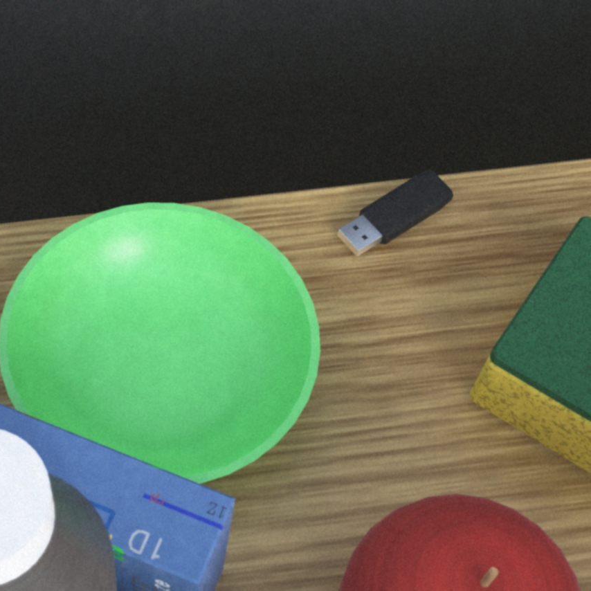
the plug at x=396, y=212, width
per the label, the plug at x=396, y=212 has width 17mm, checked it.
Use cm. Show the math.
Actual span = 1.7 cm, as given
Answer: 1.7 cm
